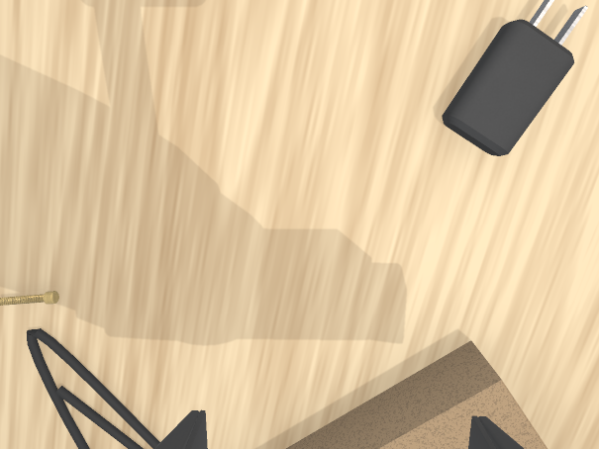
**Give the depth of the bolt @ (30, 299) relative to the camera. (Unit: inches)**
7.7 inches

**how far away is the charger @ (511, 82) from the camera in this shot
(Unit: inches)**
6.2 inches

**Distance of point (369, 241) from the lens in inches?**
7.5 inches

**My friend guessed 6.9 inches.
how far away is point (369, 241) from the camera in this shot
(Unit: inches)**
7.5 inches

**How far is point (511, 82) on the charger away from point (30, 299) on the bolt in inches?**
9.2 inches

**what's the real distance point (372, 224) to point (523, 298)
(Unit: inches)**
3.3 inches

